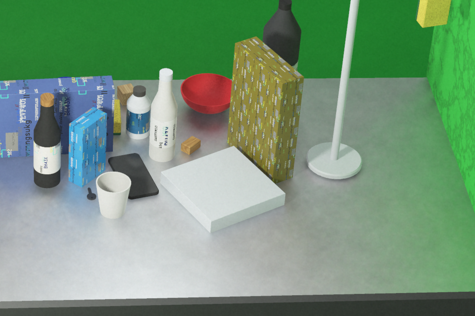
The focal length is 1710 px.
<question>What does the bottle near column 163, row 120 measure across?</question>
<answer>0.06 meters</answer>
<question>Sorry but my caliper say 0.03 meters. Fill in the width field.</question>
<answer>0.03 meters</answer>
